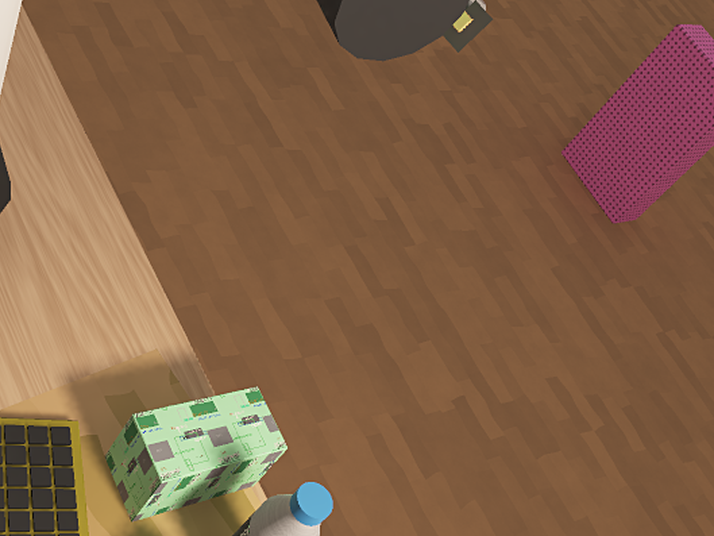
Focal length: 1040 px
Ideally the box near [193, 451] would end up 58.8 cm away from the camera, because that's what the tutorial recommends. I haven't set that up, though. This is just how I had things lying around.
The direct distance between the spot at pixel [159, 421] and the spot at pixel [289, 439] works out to 125.2 cm.
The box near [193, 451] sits 84.5 cm from the camera.
